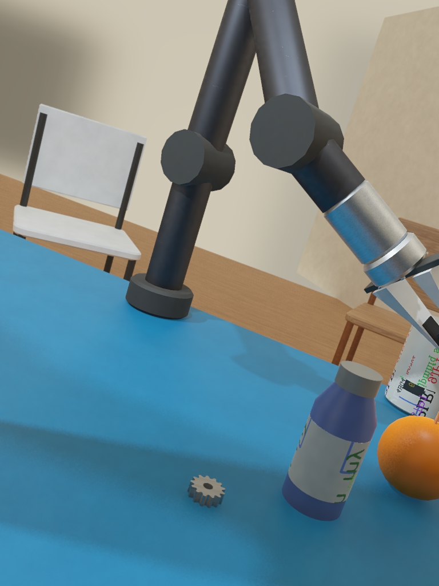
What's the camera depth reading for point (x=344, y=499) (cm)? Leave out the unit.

39.1

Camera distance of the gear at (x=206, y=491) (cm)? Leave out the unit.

36.4

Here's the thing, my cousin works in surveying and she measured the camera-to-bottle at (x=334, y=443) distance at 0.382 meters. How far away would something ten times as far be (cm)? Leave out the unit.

382

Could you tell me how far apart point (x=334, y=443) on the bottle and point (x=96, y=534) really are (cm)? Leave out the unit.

16.5

